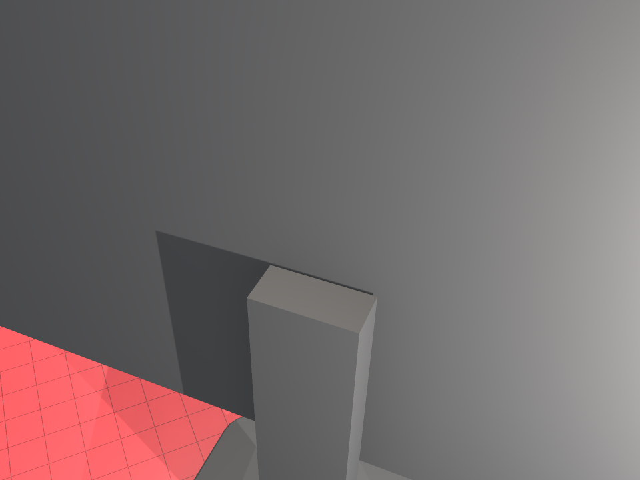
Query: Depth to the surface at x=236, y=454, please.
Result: 54.1 centimeters
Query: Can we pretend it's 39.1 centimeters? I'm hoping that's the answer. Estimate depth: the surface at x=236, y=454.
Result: 54.1 centimeters
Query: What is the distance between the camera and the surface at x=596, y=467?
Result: 31.7 centimeters
